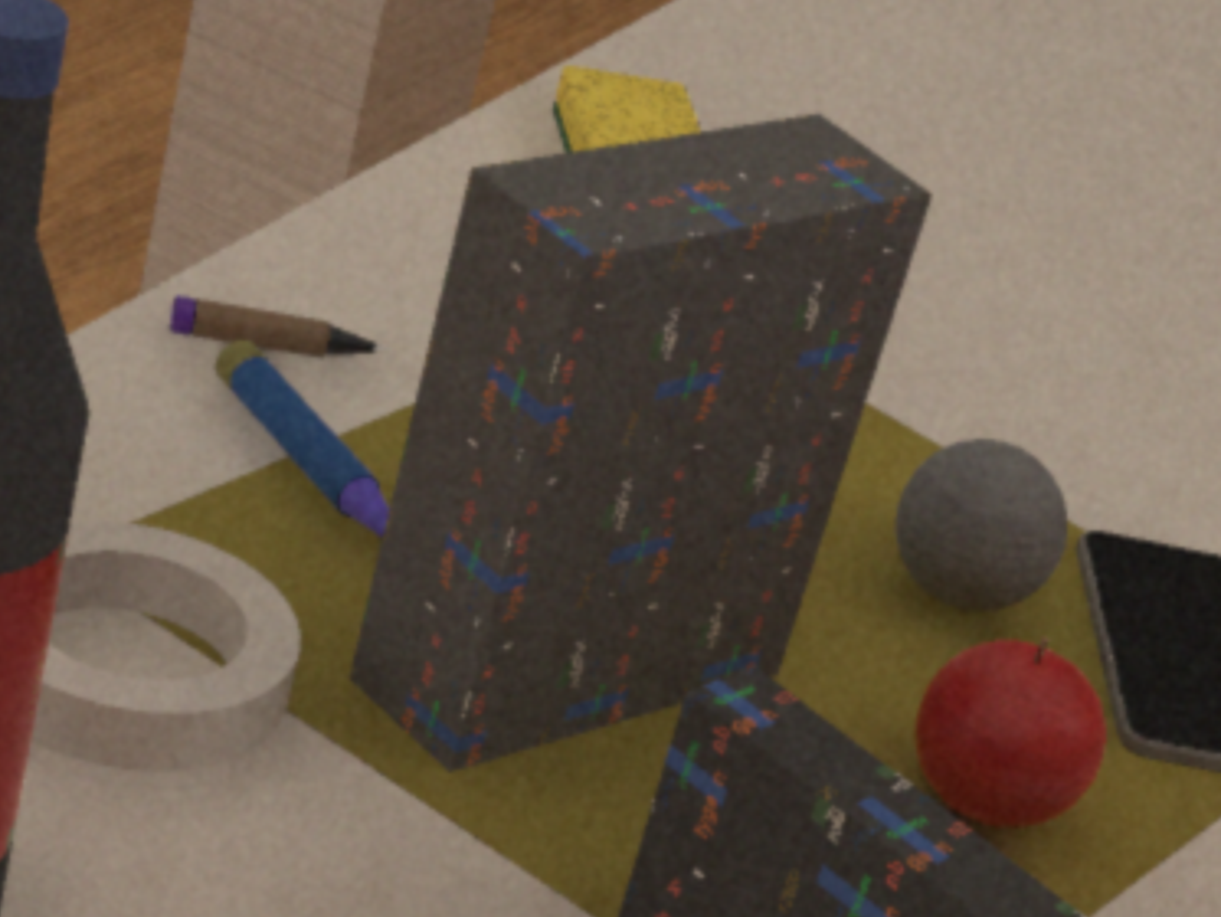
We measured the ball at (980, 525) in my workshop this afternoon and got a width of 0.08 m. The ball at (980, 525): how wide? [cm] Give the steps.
True size = 8.0 cm (given)
No estimate is needed, so the answer is 8.0 cm.
